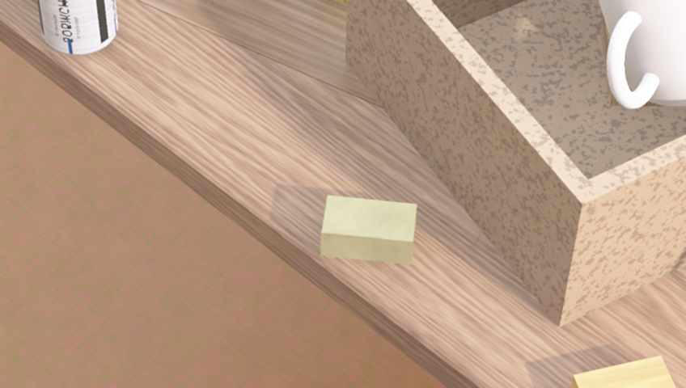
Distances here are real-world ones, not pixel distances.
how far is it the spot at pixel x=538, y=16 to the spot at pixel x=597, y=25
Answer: 42 mm.
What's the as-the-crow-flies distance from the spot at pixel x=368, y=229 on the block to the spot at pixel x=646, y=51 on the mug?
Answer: 204 mm.
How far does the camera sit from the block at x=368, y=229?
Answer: 1150 mm.
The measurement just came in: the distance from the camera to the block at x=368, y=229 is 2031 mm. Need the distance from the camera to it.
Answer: 2031 mm.
